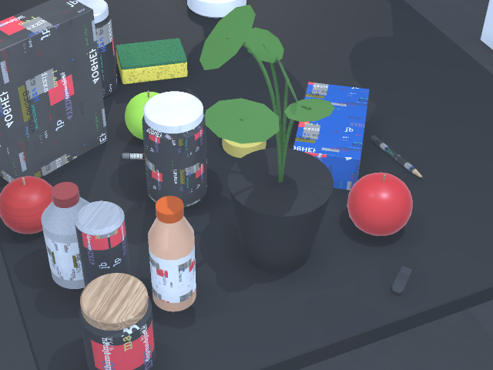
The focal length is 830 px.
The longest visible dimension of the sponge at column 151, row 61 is 0.106 m.
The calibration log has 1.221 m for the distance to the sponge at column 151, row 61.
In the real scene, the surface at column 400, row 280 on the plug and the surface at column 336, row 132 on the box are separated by 0.227 m, point to point.
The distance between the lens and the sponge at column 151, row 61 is 1.221 m.
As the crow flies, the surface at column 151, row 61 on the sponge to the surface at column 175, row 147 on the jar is 0.304 m.
